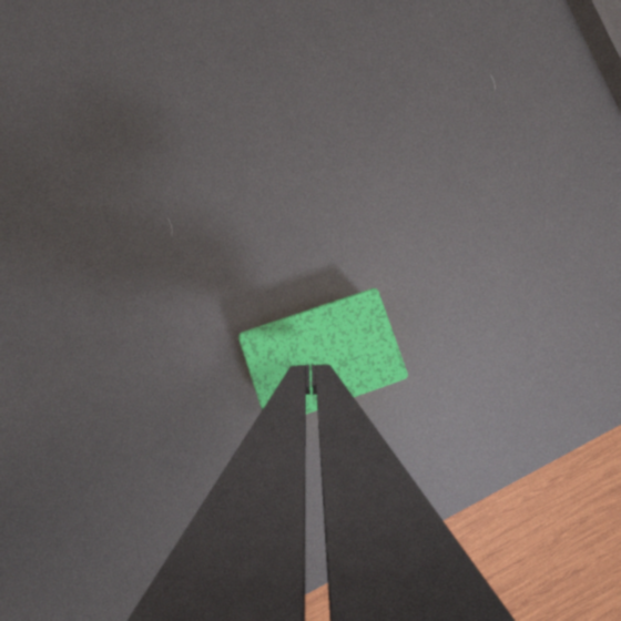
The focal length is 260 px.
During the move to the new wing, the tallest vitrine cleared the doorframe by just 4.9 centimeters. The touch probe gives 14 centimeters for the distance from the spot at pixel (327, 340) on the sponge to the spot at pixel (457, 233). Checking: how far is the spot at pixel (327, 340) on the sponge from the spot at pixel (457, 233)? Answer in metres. 0.14 m
